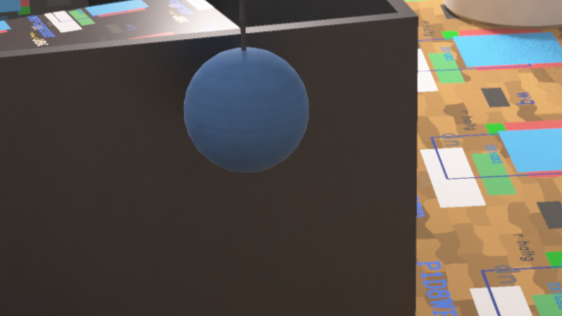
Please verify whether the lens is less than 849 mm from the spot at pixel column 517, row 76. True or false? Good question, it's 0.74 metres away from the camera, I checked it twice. true
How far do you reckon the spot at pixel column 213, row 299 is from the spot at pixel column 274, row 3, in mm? 186
